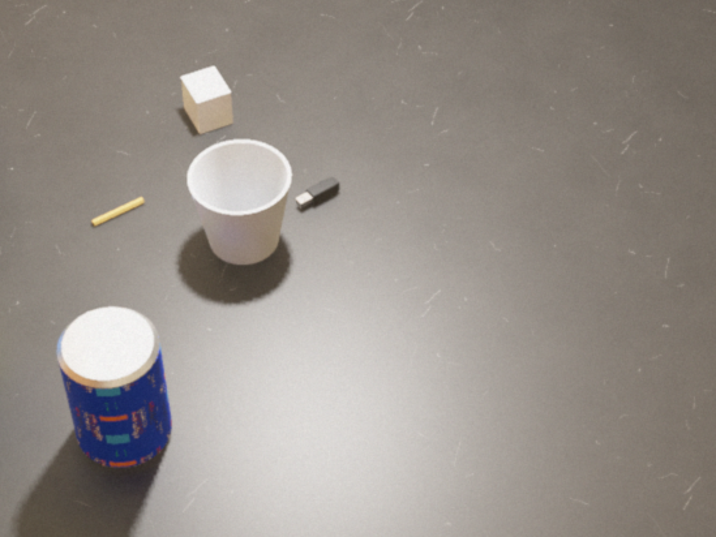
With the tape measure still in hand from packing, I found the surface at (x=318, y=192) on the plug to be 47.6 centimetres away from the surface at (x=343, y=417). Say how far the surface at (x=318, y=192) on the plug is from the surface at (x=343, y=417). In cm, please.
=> 47.6 centimetres
